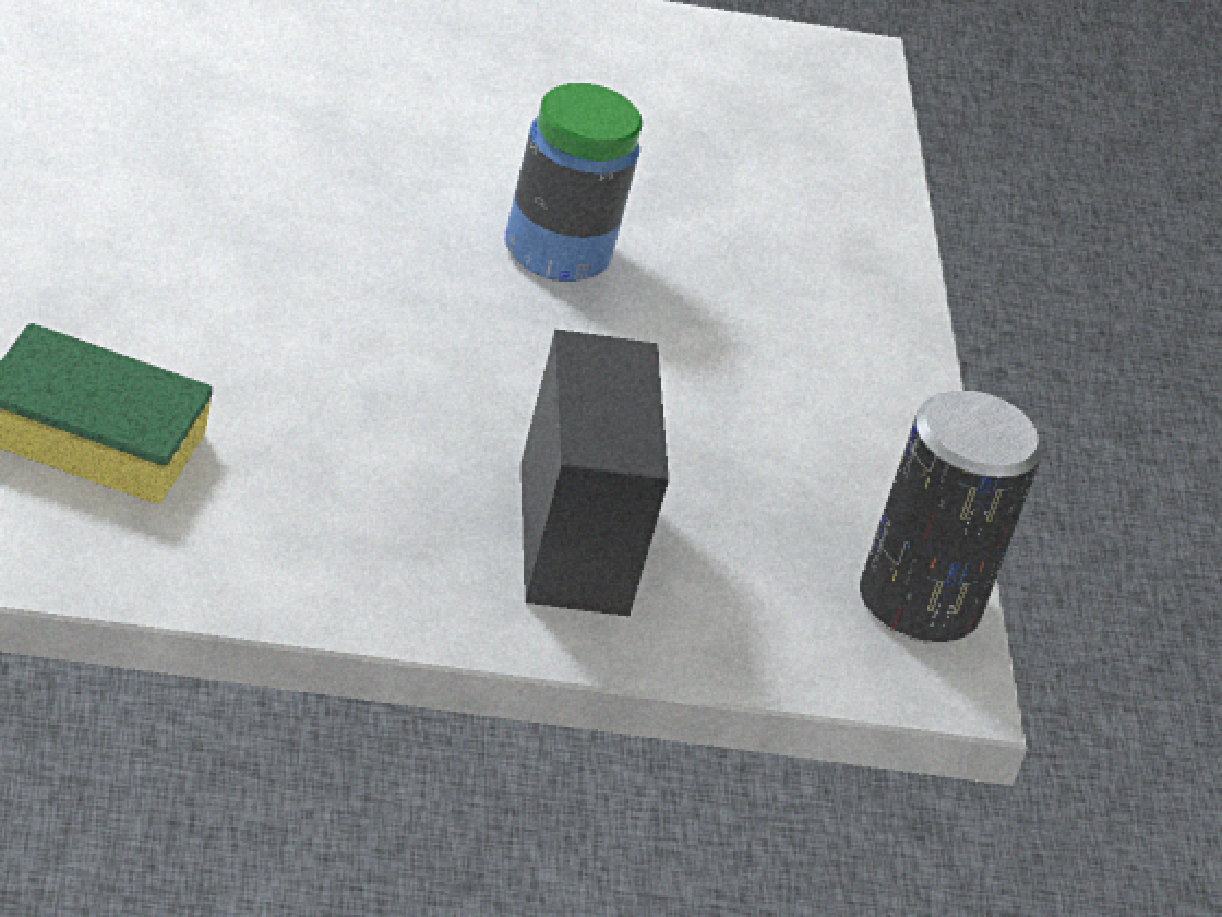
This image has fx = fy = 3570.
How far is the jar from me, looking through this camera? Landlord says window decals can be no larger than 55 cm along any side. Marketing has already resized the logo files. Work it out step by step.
Real size ≈ 11.2 cm
Opposite edges: (550, 279), (598, 86)
Apparent size = sqrt((598 - 550)^2 + (279 - 86)^2) = 199 px
Depth = focal length * real size / apparent size = 3570 * 11.2 / 199 = 200.9 cm
